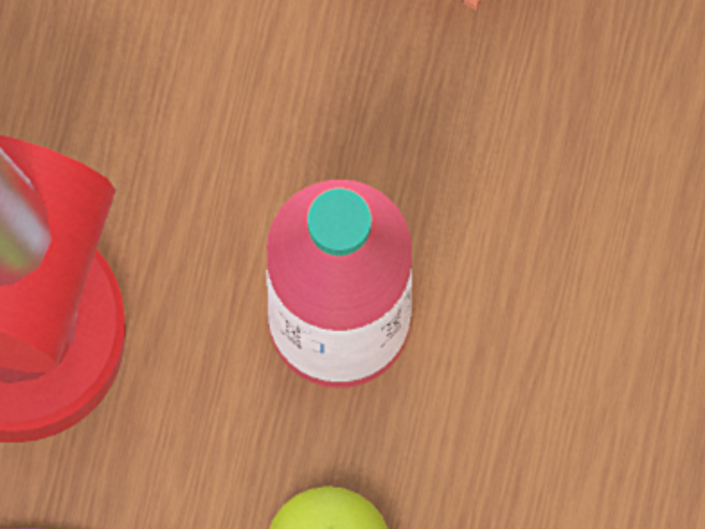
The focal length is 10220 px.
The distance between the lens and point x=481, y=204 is 5.03 meters.
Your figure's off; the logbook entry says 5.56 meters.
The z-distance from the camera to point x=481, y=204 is 5.56 meters.
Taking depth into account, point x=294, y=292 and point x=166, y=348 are 0.18 meters apart.
